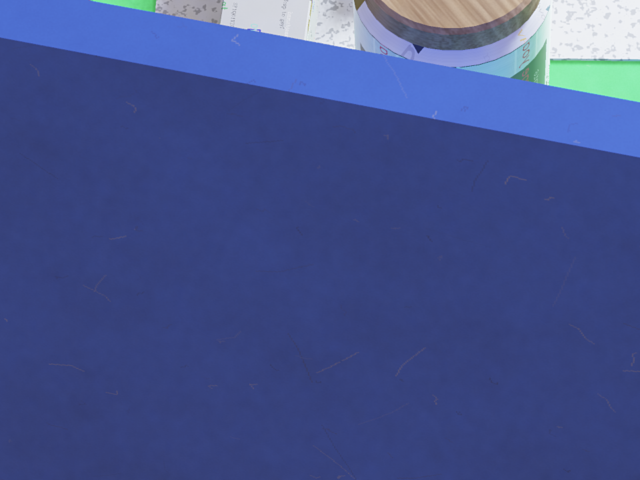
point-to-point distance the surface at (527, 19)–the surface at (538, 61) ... 0.033 metres.
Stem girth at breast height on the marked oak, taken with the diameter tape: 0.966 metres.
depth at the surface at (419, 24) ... 1.337 metres.
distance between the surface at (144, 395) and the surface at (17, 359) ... 0.047 metres.
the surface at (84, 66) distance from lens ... 0.968 metres.
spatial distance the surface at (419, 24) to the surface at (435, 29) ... 0.008 metres.
